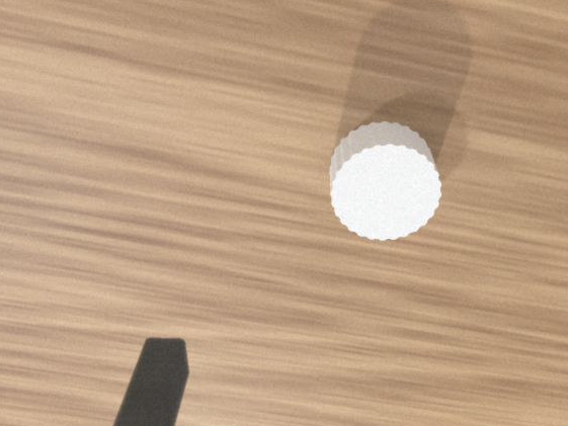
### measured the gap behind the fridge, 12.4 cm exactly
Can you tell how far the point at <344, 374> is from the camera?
28.3 cm.

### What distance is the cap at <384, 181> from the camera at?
21.3 cm or so.

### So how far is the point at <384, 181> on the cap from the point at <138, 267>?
Around 10.3 cm.

